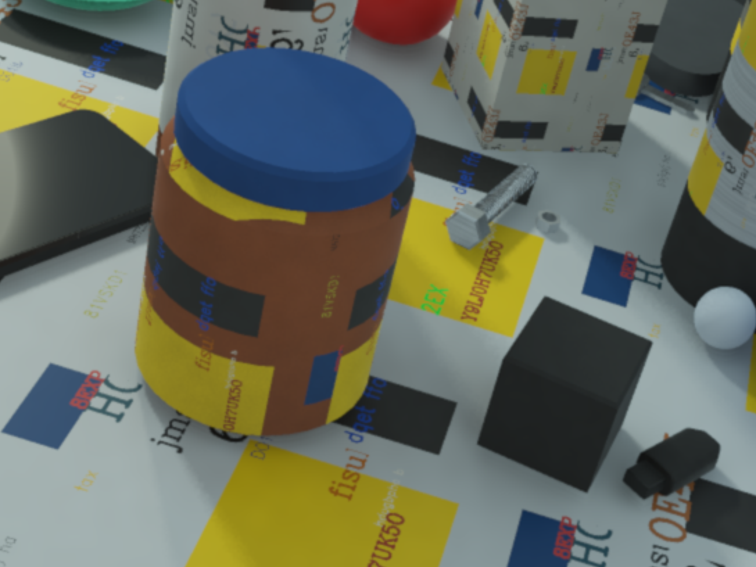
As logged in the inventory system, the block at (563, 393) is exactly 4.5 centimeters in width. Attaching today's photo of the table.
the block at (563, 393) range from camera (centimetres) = 53.5
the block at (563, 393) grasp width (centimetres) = 4.5
